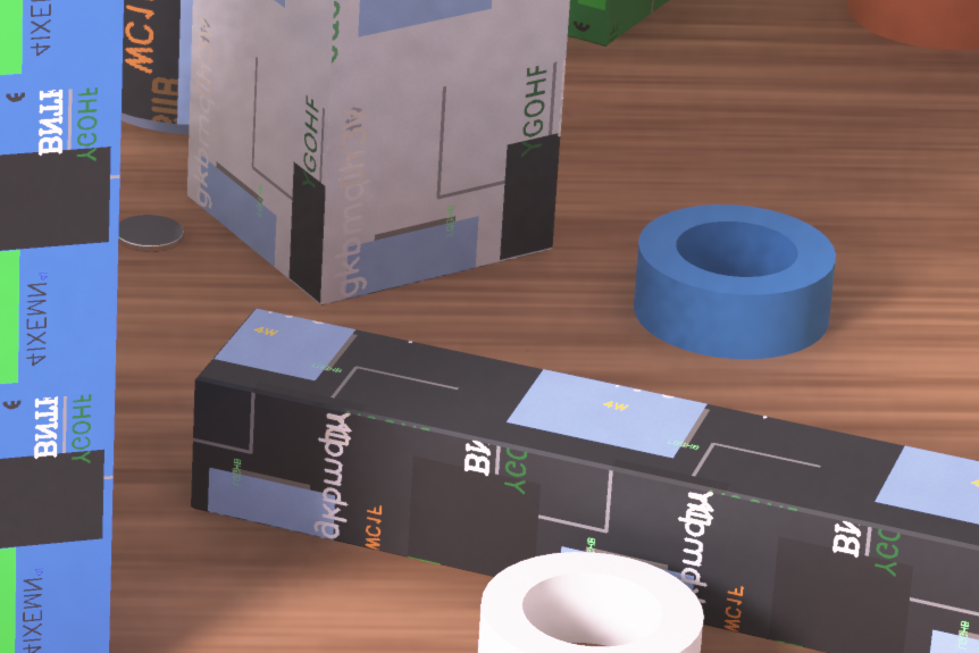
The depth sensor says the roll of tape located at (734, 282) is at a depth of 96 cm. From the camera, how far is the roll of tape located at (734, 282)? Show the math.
Distance from the camera ≈ 96.0 cm (as stated)
So the depth is 96.0 cm.
